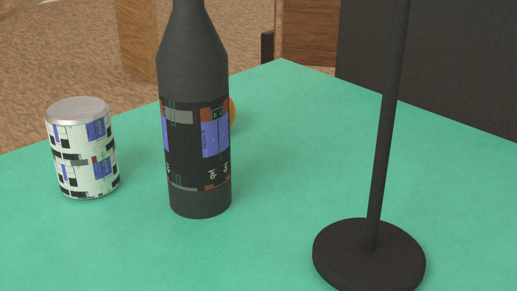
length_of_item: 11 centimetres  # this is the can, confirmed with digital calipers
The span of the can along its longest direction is 11 centimetres.
